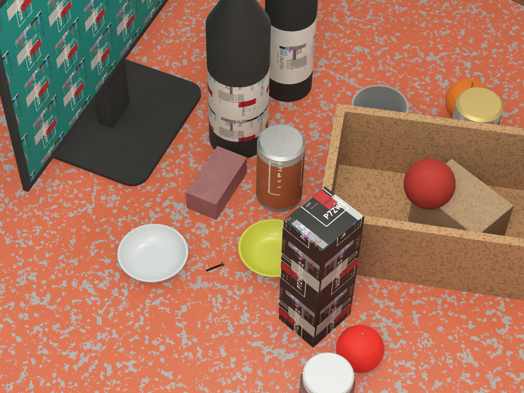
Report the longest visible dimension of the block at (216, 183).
0.1 meters.
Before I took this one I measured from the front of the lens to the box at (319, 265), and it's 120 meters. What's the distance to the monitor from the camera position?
1.52 meters.
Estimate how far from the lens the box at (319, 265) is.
It looks closer to 1.36 meters, so I'd double-check that 120 meters.
